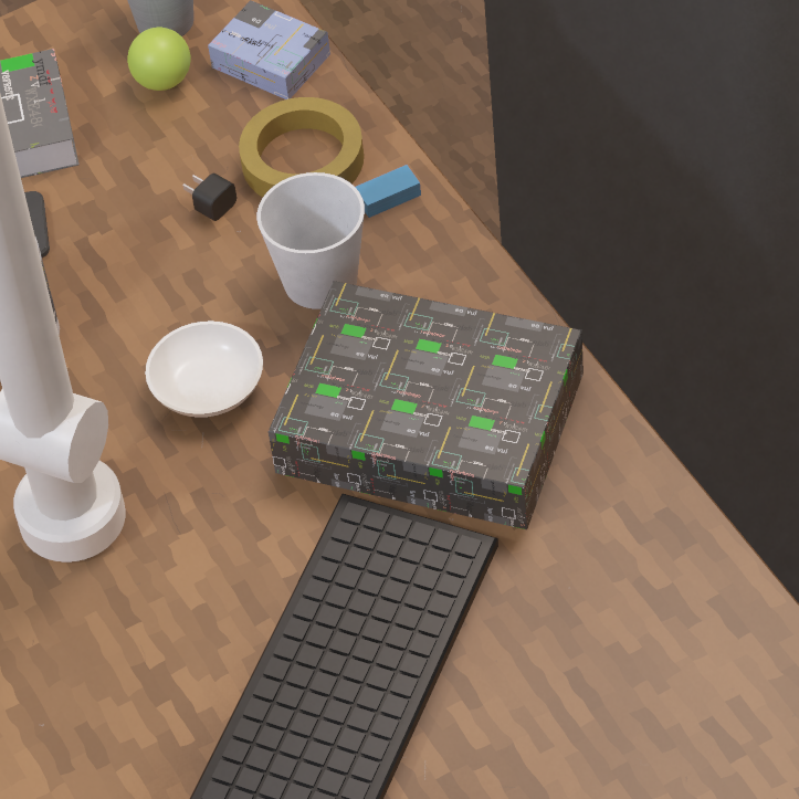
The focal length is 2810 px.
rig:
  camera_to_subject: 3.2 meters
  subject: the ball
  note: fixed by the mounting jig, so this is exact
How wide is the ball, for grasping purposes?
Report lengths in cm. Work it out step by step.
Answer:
Distance from the camera = 320.0 cm (as stated)
Endpoints: (128, 59), (189, 59)
Size in pixels = 189 - 128 = 61 px
True size = distance from the camera * size in pixels / focal length = 320.0 * 61 / 2810 = 6.9 cm
